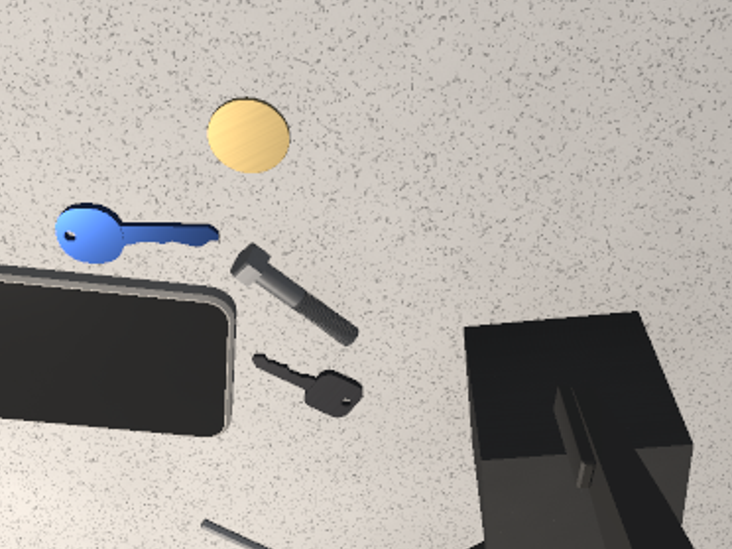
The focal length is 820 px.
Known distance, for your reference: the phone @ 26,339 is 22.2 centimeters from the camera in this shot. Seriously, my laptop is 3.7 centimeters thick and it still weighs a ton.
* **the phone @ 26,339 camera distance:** 22.2 centimeters
